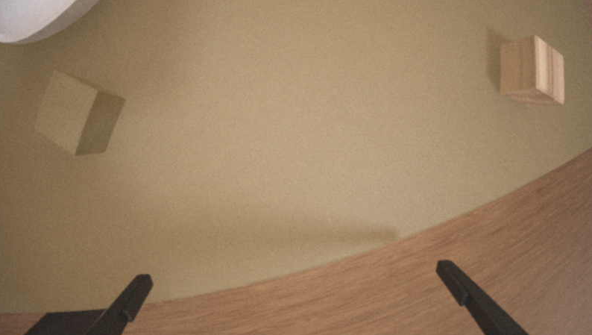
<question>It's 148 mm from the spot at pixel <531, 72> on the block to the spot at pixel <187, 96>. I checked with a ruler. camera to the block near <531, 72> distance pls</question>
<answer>approximately 94 mm</answer>
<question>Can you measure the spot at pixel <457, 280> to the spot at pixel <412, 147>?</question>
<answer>approximately 57 mm</answer>
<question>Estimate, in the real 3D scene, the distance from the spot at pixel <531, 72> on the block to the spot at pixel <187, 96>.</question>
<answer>148 mm</answer>
